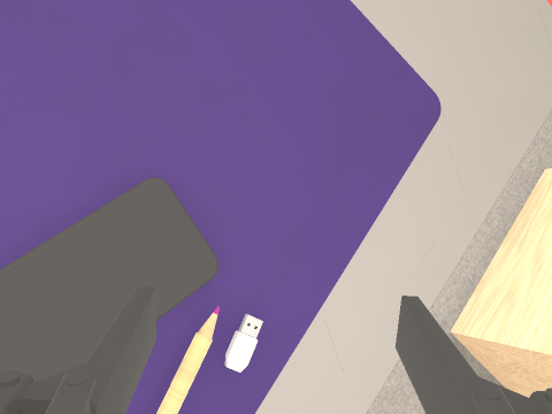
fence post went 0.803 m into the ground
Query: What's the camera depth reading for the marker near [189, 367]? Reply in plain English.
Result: The camera is 0.291 m from the marker near [189, 367].
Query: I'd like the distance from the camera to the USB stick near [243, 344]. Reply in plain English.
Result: 0.309 m.
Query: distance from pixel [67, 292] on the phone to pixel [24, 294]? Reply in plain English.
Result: It's about 0.021 m.
